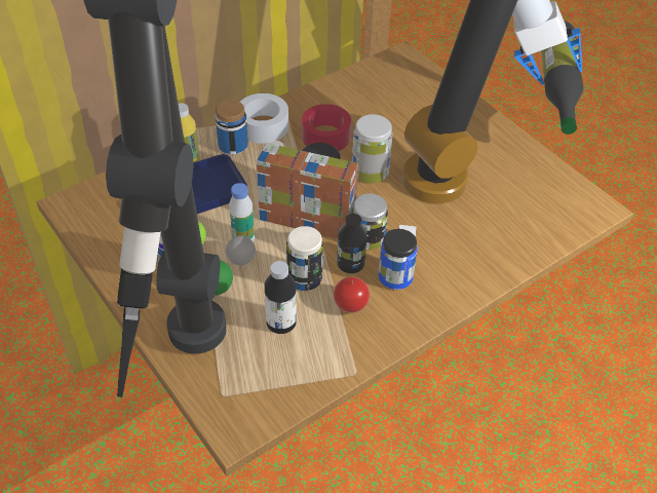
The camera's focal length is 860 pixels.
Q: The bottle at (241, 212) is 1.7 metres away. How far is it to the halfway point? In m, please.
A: 0.85 metres
